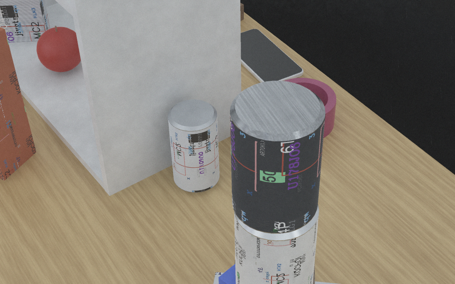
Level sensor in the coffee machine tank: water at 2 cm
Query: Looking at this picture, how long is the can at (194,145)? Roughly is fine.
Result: Around 13 cm long.
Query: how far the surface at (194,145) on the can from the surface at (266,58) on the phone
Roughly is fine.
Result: About 35 cm, straight-line.
